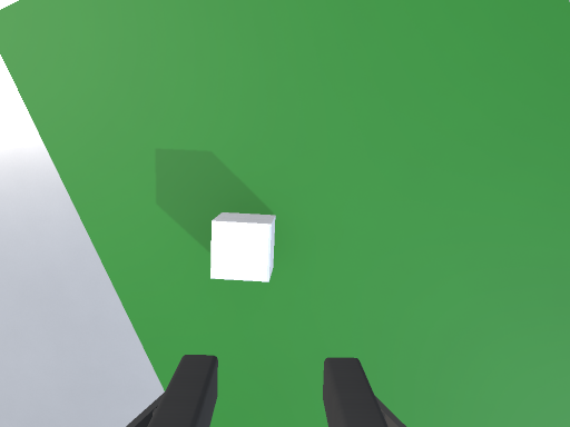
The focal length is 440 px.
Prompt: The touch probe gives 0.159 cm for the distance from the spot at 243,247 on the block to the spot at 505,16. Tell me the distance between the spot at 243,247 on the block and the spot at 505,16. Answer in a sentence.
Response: Roughly 0.159 metres. The 0.159 cm figure must have the wrong number or unit.

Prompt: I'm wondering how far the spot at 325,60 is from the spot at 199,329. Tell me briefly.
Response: ~0.149 metres

